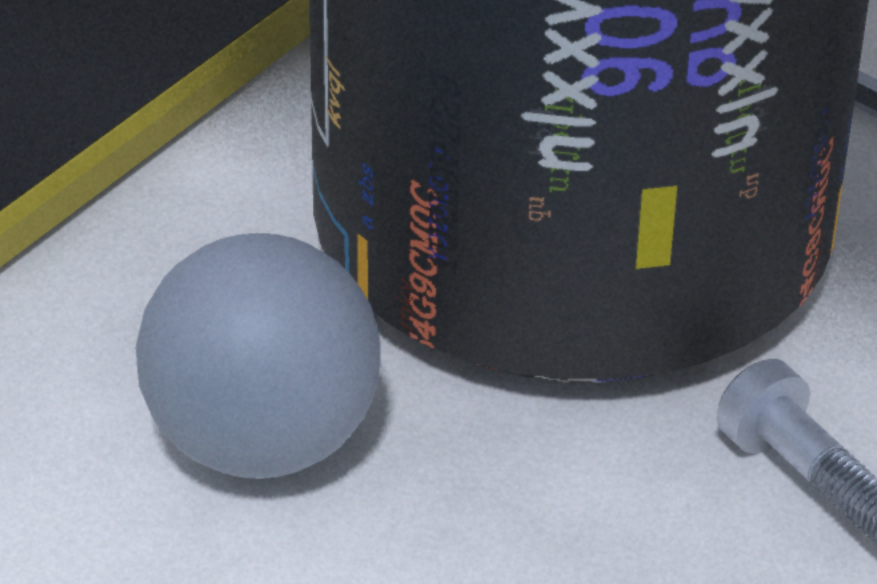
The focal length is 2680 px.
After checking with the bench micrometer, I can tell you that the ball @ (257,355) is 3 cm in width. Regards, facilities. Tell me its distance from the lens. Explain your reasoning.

True span ≈ 3.0 cm (from the question)
Edge pixels: (136, 356), (380, 356)
Apparent span = 380 - 136 = 244 px
Distance from the camera = focal length · true span / apparent span = 2680 · 3.0 / 244 = 33.0 cm
